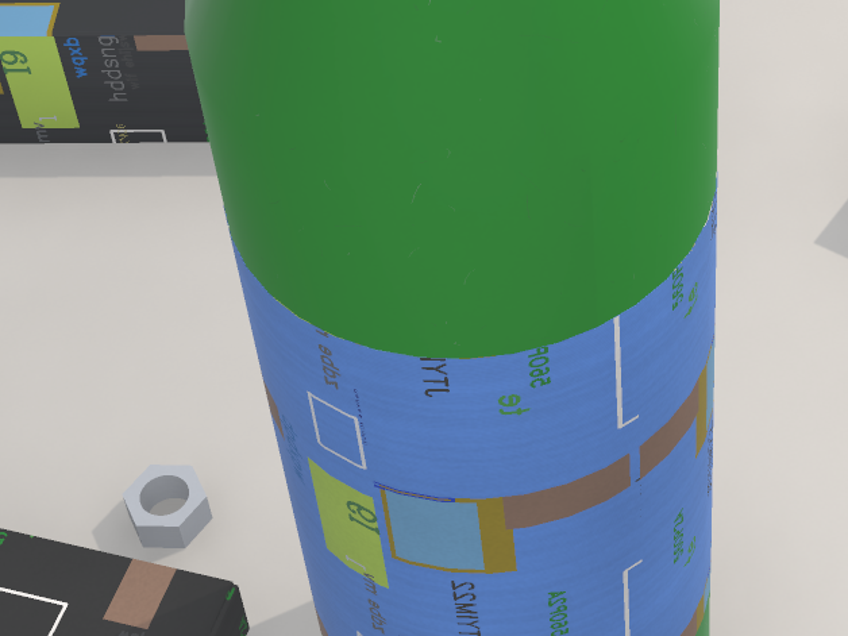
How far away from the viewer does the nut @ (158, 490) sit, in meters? 0.471
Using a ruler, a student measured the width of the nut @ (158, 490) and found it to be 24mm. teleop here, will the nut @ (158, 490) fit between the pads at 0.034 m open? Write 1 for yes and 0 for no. 1
